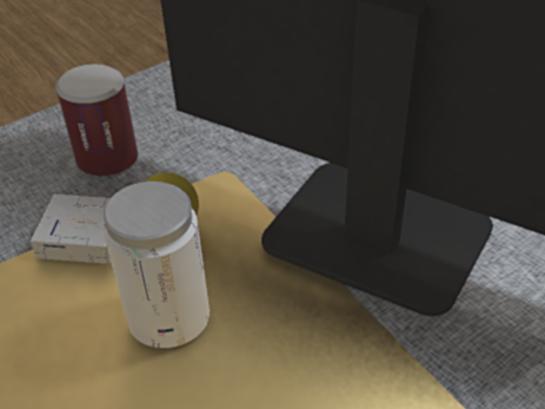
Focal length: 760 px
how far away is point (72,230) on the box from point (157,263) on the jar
Roughly 20.5 cm in a straight line.
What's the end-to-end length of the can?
I'd put the can at 12.6 cm.
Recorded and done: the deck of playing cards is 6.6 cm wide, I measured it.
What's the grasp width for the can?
About 7 cm.
